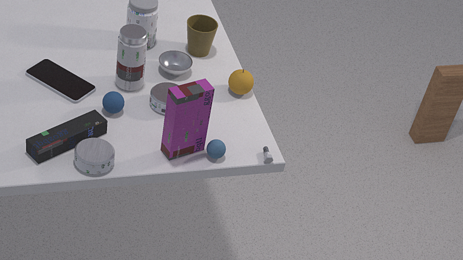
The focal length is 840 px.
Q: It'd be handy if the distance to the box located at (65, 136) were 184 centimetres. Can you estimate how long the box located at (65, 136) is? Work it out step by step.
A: Distance ≈ 180.1 cm
Edge pixels: (28, 153), (105, 118)
Size in pixels = √((105 − 28)² + (153 − 118)²) = 85 px
Actual size = distance × size in pixels ÷ focal length = 180.1 × 85 ÷ 840 = 18.2 cm
